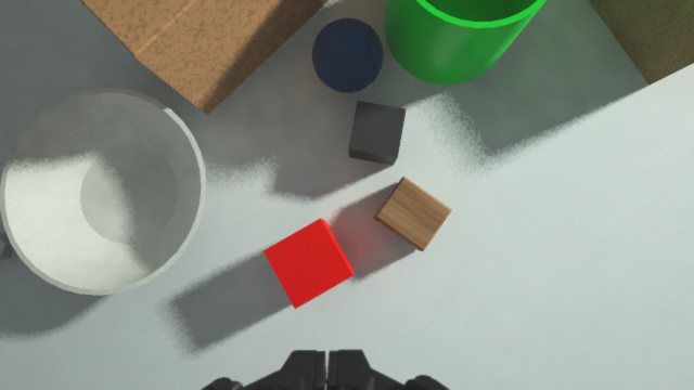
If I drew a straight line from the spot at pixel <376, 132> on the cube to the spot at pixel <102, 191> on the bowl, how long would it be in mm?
176
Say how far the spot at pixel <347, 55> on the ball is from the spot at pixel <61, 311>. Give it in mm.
235
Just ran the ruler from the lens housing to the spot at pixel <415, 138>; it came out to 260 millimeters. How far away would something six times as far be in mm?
1560
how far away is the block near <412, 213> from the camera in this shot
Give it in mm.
234
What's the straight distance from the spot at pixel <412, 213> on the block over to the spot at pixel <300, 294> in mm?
74
